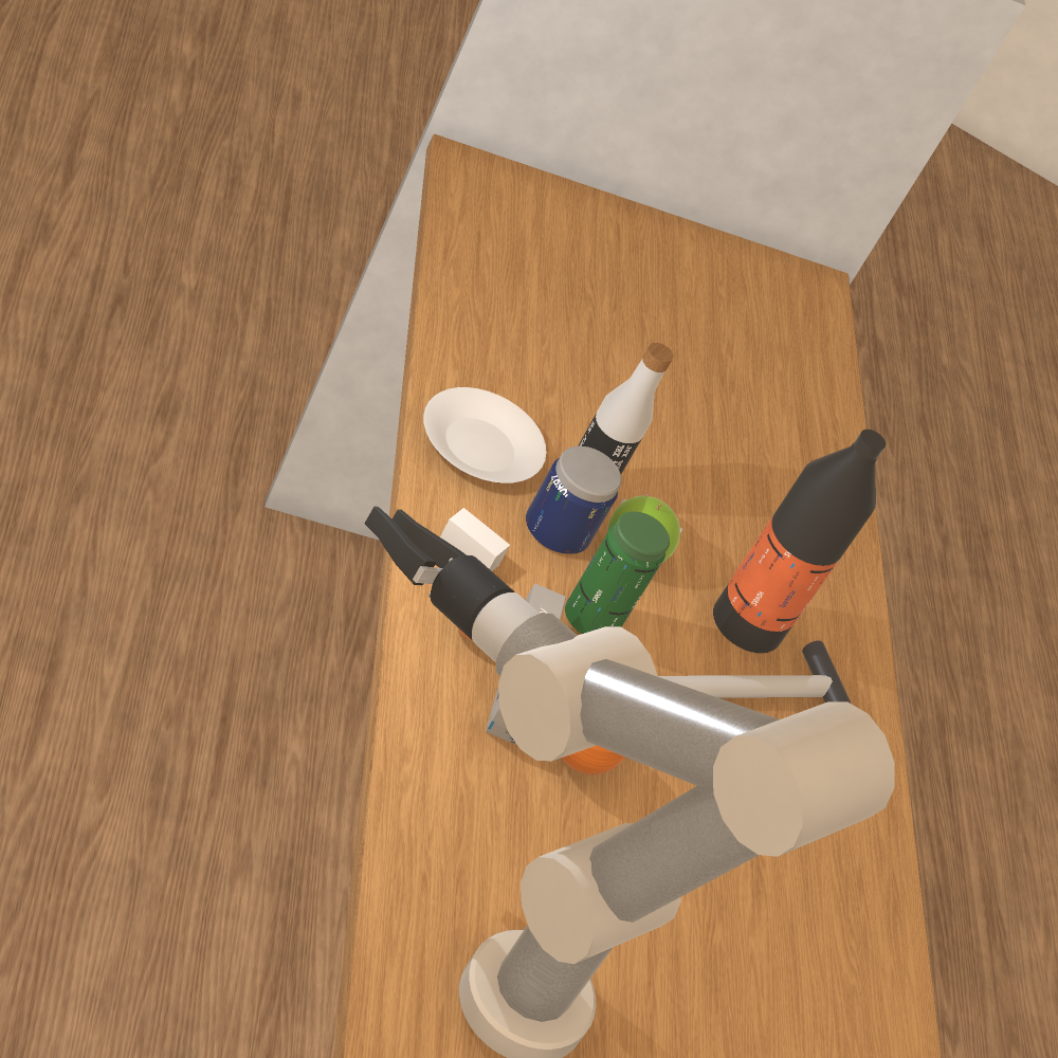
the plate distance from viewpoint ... 2.63 meters
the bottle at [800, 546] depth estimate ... 2.44 meters
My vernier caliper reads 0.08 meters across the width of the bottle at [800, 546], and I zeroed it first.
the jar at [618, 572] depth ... 2.22 meters
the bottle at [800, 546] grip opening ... 0.08 meters
